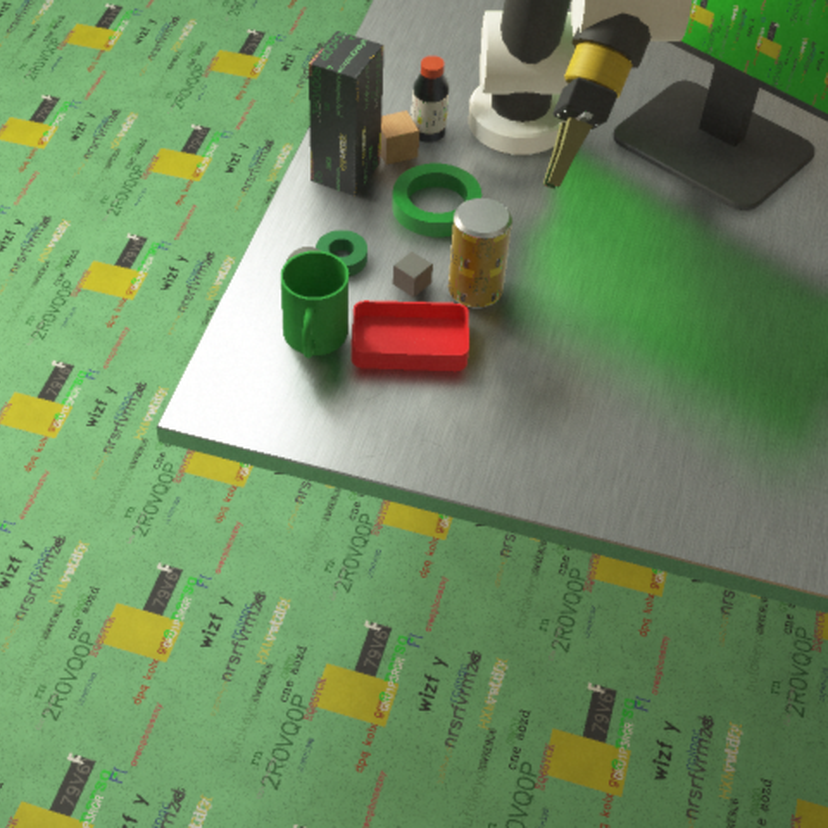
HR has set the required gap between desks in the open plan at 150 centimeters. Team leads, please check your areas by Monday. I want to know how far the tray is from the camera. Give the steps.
Real size ≈ 13.5 cm
Edges: (352, 334), (467, 337)
Size in the image = √((467 − 352)² + (337 − 334)²) = 115 px
Focal length ≈ 1410 px
Depth = focal length × real size ÷ size in the image = 1410 × 13.5 ÷ 115 = 165.5 cm
